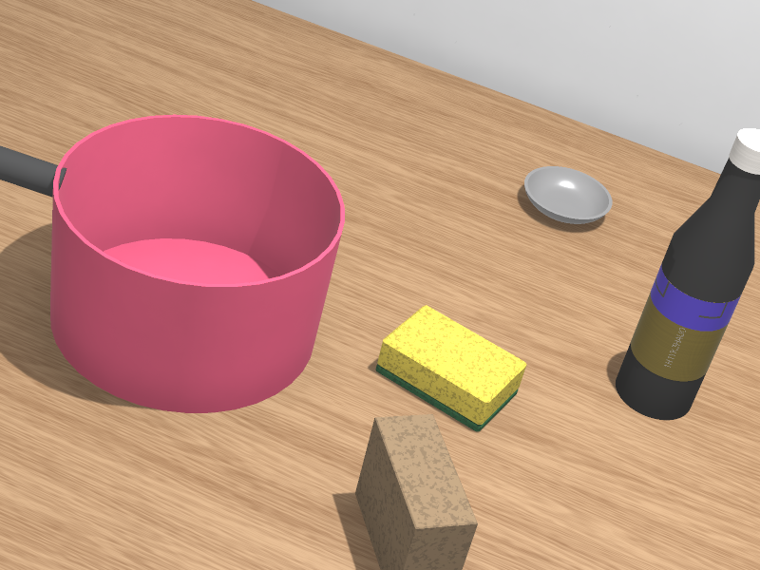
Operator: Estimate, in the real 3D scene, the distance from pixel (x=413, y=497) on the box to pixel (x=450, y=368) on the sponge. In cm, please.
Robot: roughly 18 cm
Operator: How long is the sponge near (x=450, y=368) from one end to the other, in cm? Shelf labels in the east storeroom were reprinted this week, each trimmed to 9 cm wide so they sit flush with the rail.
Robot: roughly 10 cm
